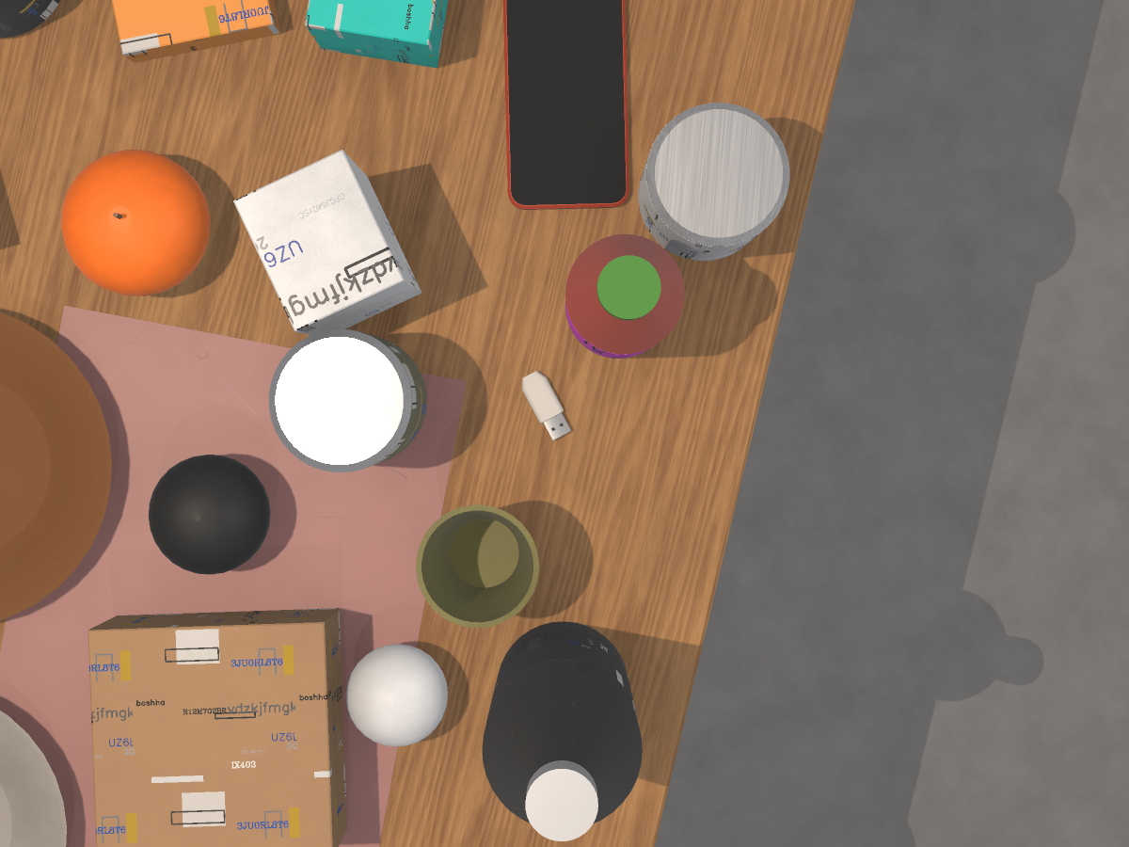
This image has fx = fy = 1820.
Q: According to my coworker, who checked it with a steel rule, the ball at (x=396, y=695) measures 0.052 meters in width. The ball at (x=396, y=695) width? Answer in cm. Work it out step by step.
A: Physical size ≈ 5.2 cm (as stated)
There's nothing to calculate: the width is 5.2 cm.
